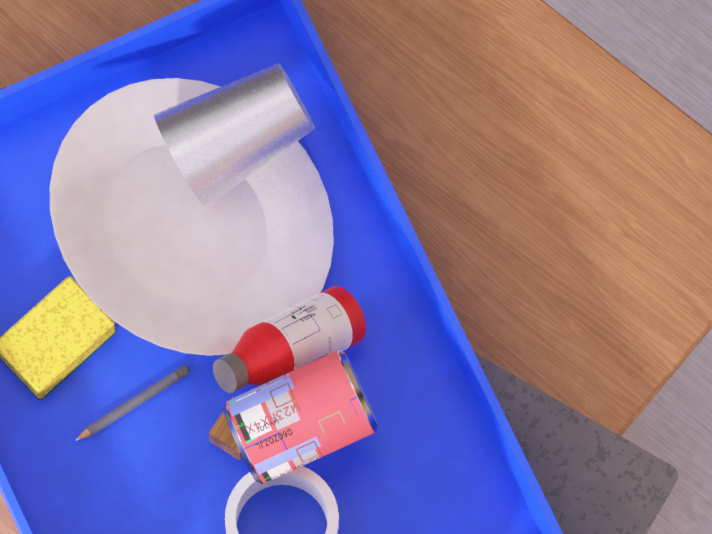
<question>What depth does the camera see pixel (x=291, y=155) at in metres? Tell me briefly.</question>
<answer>About 4.01 metres from the camera.</answer>
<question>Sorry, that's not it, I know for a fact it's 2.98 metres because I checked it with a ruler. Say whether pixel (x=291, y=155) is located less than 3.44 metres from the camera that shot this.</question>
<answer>Yep</answer>
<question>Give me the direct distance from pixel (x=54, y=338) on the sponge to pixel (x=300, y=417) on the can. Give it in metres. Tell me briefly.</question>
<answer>I get 0.18 metres.</answer>
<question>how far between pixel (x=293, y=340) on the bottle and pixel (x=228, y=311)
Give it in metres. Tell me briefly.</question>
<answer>0.06 metres</answer>
